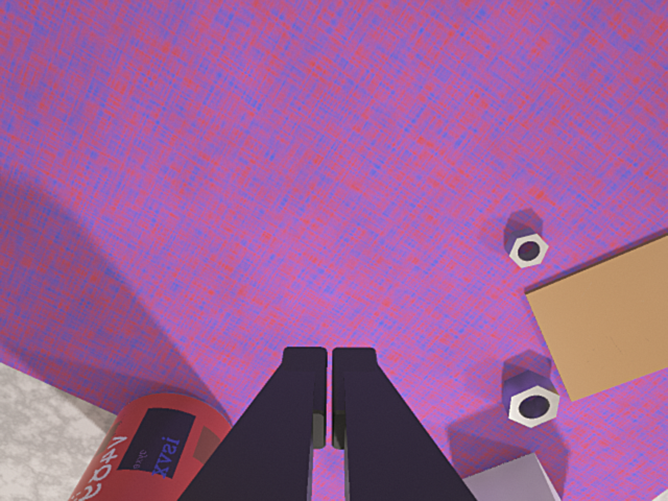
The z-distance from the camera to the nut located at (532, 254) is 23.6 cm.
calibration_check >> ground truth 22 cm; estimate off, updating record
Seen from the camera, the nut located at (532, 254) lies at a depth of 22 cm.
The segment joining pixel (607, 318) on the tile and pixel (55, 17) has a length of 27.4 cm.
